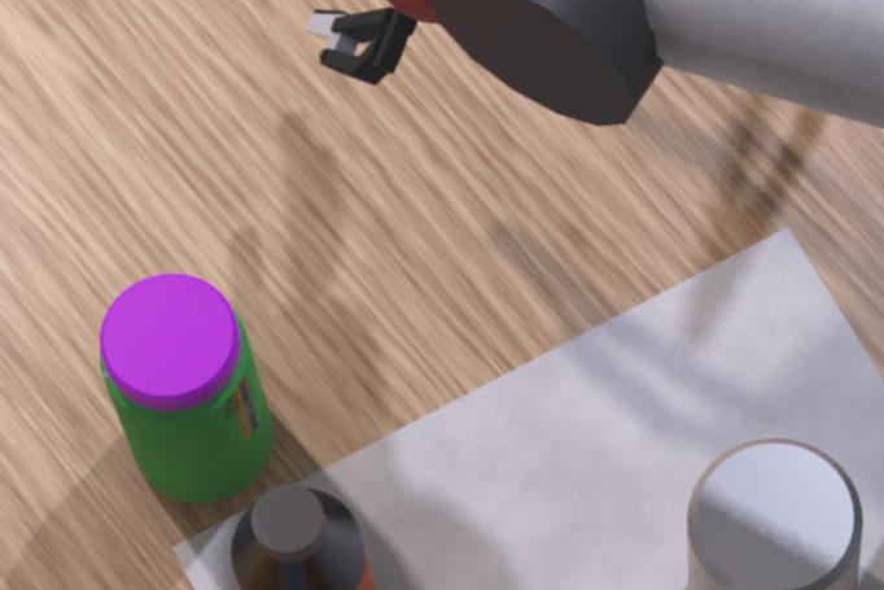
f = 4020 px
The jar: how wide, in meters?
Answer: Width-wise, the jar comes in at 0.06 m.
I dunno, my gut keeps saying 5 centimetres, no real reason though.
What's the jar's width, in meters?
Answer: The width across the jar works out to 0.06 m.
